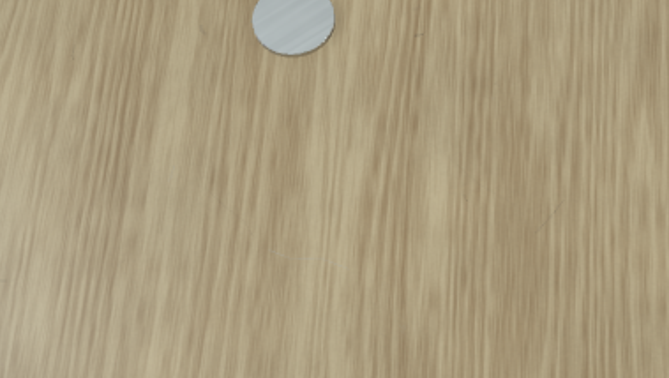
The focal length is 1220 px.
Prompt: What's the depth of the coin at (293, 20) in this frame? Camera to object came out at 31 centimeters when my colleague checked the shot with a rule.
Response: 31 centimeters

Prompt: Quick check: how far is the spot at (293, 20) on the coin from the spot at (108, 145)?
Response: ~5 centimeters

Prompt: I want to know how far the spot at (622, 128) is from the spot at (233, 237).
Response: ~10 centimeters

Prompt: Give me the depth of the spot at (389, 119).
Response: ~30 centimeters

